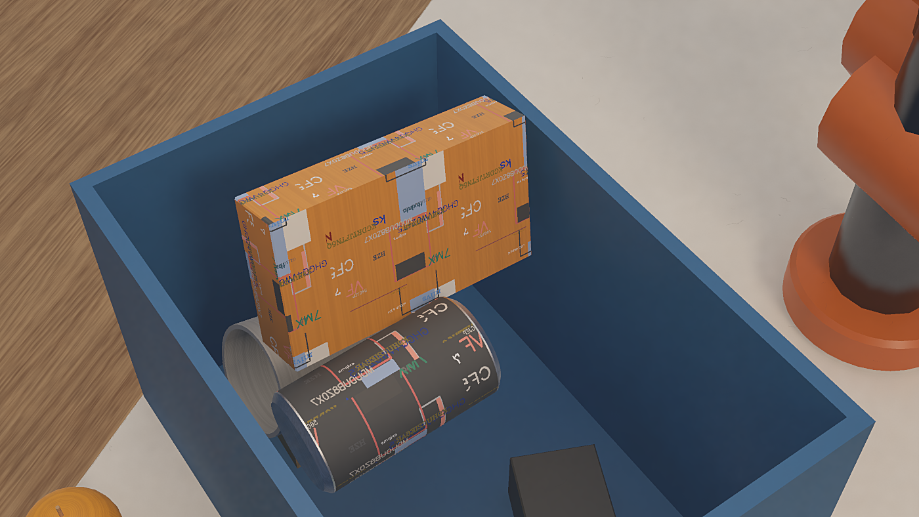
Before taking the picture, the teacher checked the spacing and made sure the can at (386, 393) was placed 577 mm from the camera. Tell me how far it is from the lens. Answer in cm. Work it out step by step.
Depth ≈ 57.7 cm (from the question)
No estimate is needed, so the answer is 57.7 cm.
